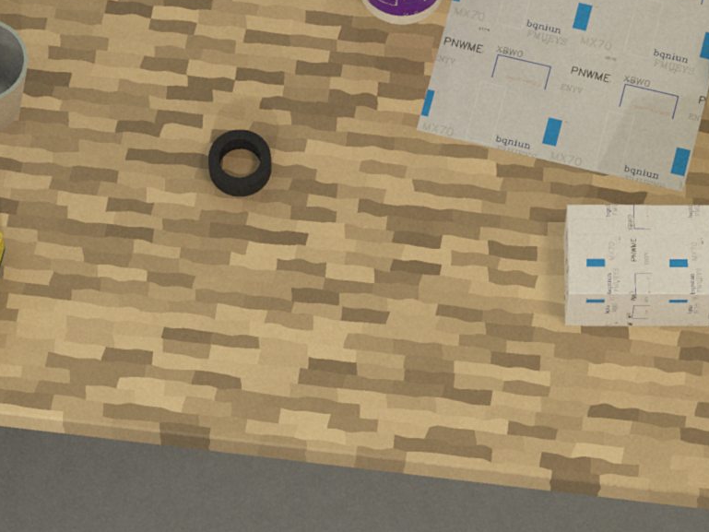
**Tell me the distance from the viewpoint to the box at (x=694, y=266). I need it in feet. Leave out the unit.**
11.4

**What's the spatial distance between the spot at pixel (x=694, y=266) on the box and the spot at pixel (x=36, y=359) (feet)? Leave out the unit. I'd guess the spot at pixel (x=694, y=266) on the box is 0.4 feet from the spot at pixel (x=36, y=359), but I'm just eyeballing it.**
1.6

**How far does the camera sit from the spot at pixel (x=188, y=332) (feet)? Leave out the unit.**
11.6

